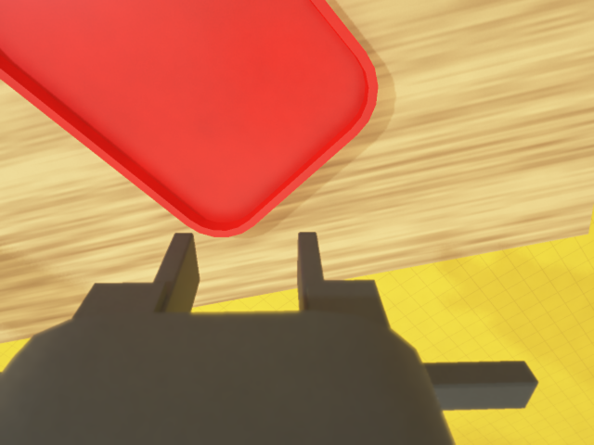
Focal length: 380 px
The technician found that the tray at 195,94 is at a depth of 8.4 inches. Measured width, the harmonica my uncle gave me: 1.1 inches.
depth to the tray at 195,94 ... 8.4 inches
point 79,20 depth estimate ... 7.7 inches
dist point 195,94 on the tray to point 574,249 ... 11.1 inches
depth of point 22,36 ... 7.8 inches
